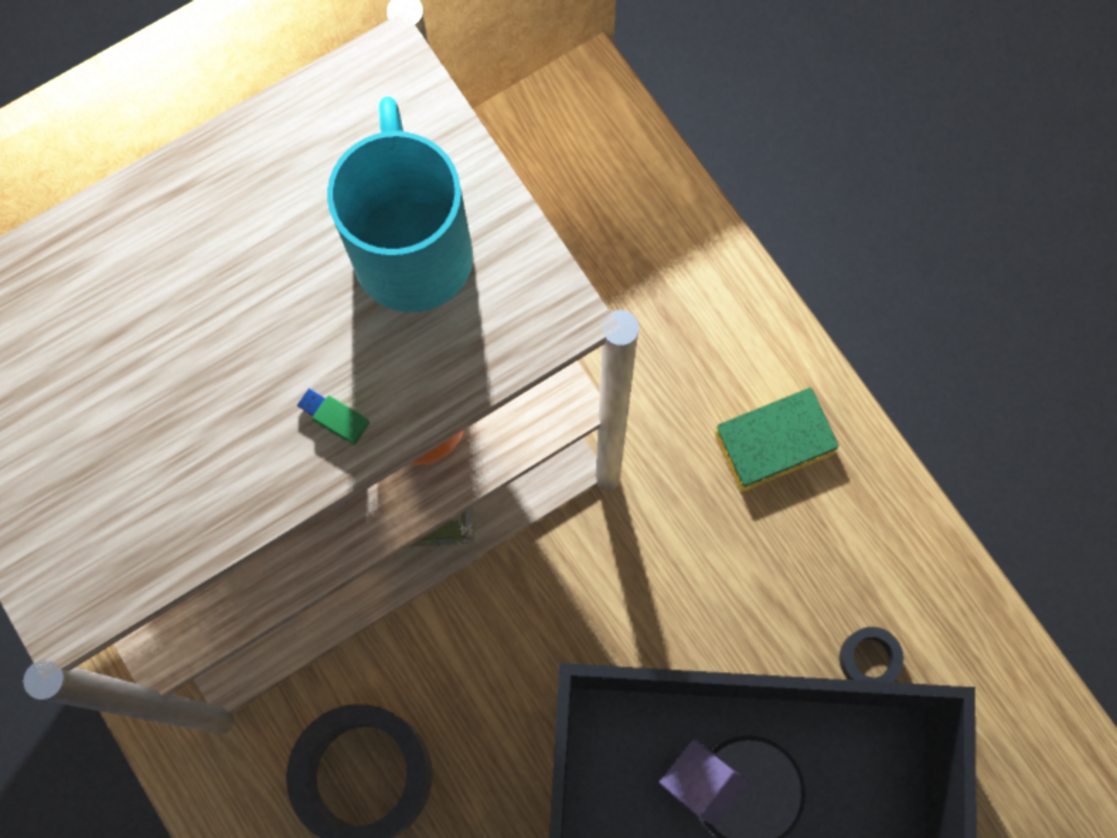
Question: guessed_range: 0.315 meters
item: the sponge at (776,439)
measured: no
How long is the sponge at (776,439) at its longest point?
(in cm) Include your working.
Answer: Depth ≈ 115.9 cm
Opposite edges: (726, 459), (826, 418)
Apparent span = √((826 − 726)² + (459 − 418)²) = 108 px
Focal length ≈ 1420 px
True span = depth × apparent span / focal length = 115.9 × 108 / 1420 = 8.8 cm
